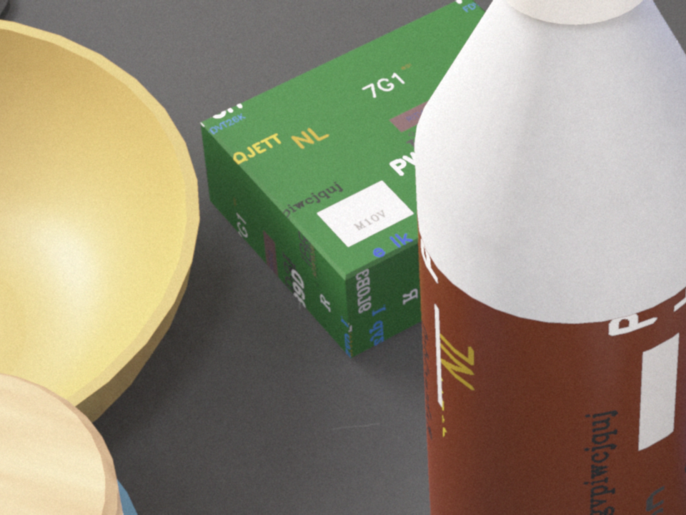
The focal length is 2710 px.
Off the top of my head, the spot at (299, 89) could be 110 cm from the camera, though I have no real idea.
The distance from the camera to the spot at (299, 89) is 68.1 cm.
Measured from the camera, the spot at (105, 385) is 59.9 cm away.
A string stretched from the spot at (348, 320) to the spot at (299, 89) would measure 6.8 cm.
